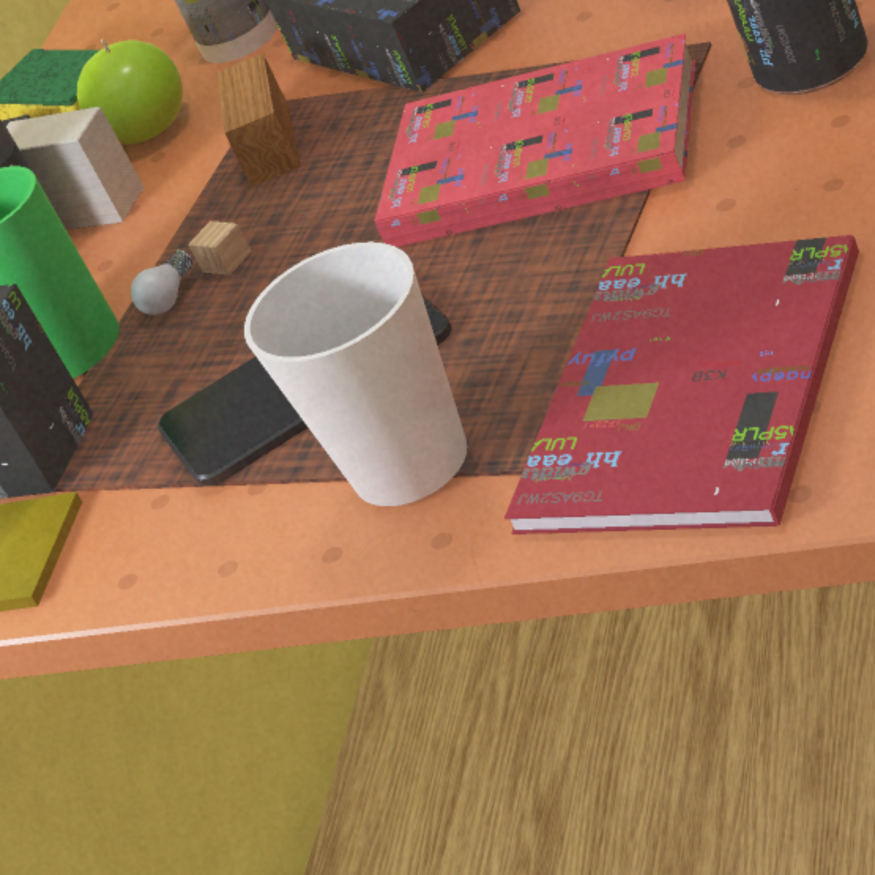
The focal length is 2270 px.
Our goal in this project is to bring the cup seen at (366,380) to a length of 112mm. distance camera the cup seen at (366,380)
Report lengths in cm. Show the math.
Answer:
True span ≈ 12.8 cm
Edges: (300, 263), (455, 473)
Span in pixels = sqrt((455 - 300)^2 + (473 - 263)^2) = 261 px
Depth = focal length * true span / span in pixels = 2270 * 12.8 / 261 = 111.3 cm
